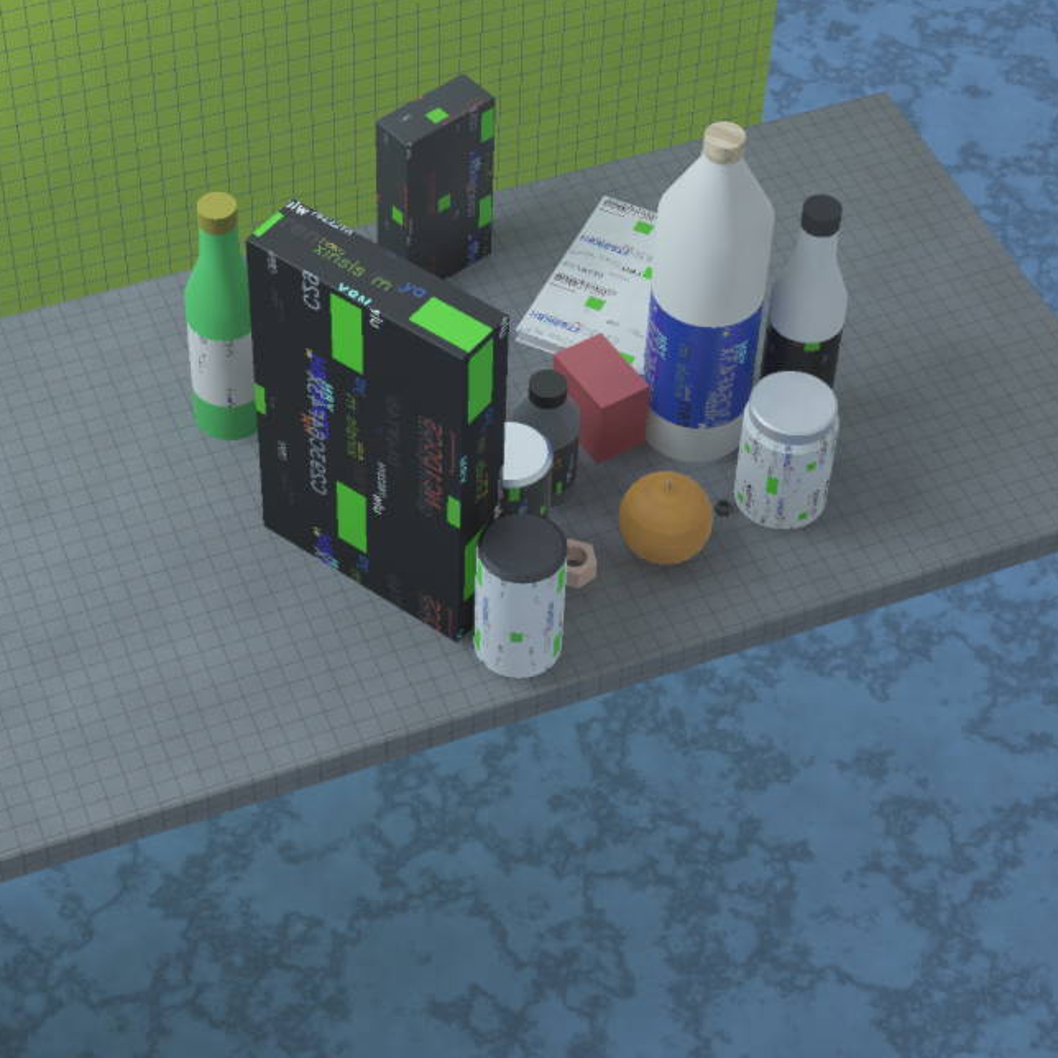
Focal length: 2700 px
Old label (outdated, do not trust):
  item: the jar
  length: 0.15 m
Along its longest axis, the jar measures 0.13 m.
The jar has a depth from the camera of 2.06 m.
